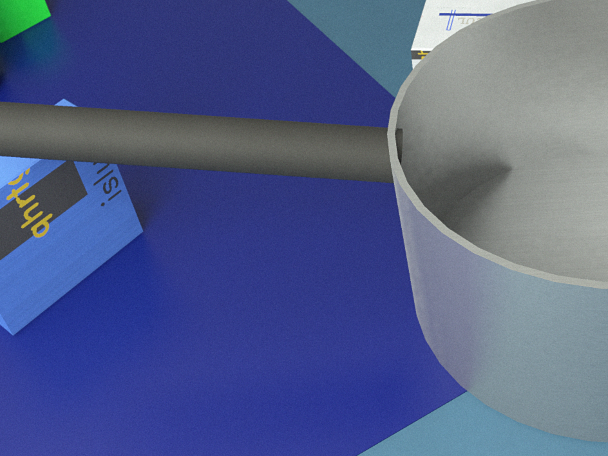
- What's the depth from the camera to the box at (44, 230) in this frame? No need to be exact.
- ~47cm
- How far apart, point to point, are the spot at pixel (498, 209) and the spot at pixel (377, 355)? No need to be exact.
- ~10cm
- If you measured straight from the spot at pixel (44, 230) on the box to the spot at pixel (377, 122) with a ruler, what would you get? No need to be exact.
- ~19cm
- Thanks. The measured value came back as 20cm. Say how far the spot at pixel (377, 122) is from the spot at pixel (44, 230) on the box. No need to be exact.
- 20cm
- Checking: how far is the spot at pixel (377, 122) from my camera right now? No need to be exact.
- ~58cm
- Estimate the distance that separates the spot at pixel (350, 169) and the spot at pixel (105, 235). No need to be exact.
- ~17cm
